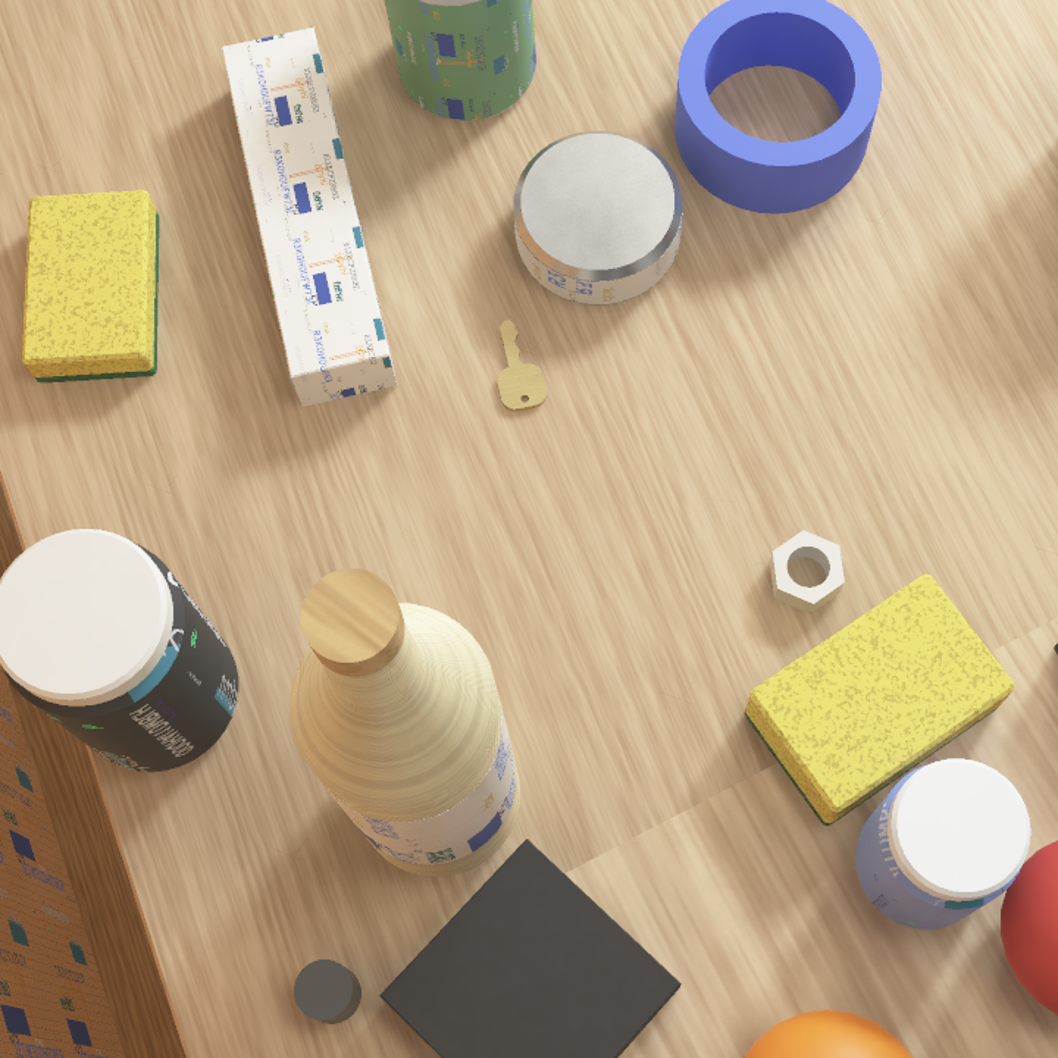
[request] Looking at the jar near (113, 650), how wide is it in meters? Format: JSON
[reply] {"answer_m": 0.074}
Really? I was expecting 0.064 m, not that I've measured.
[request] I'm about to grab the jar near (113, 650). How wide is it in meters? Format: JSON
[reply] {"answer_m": 0.074}
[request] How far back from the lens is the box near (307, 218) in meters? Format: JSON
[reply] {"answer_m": 0.884}
